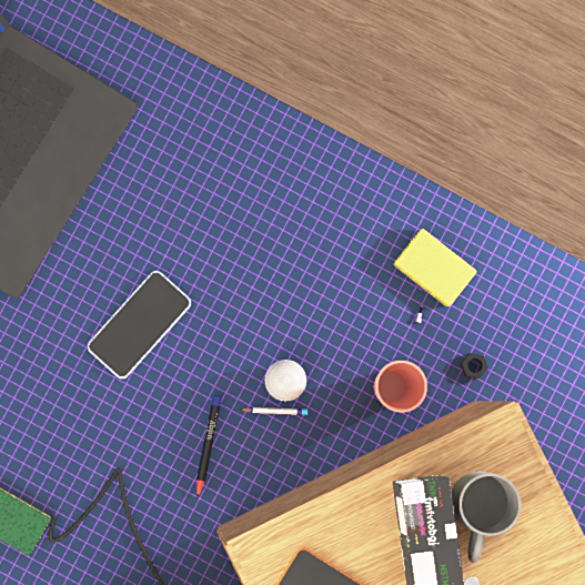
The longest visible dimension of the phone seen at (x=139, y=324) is 0.5 feet.
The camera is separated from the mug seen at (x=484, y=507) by 8.1 feet.
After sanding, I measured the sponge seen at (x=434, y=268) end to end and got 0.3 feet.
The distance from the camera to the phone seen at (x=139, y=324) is 8.6 feet.
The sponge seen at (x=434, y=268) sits 8.6 feet from the camera.
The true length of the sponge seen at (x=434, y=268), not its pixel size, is 0.3 feet.
